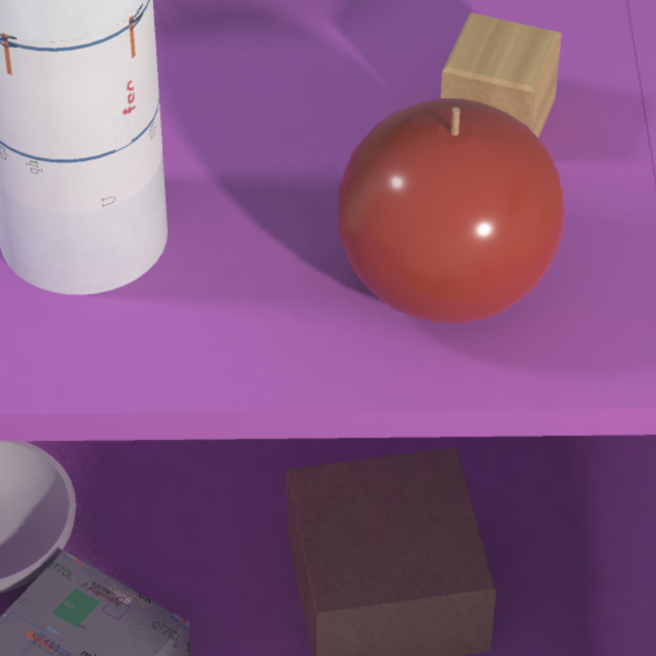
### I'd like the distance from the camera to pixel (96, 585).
106.8 cm.

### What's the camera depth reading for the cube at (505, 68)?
86.1 cm.

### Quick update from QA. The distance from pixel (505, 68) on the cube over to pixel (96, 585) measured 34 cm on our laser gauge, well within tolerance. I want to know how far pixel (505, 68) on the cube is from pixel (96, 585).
34 cm.

